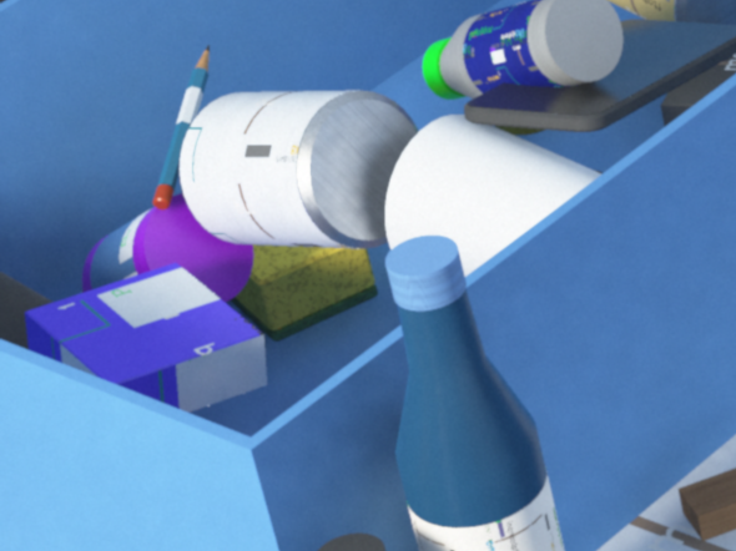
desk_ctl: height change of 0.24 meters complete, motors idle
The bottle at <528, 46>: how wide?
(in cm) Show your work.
Depth ≈ 183.2 cm
Edges: (511, 6), (531, 85)
Apparent span = √((531 − 511)² + (85 − 6)²) = 81 px
Focal length ≈ 3870 px
Real span = depth × apparent span ÷ focal length = 183.2 × 81 ÷ 3870 = 3.8 cm
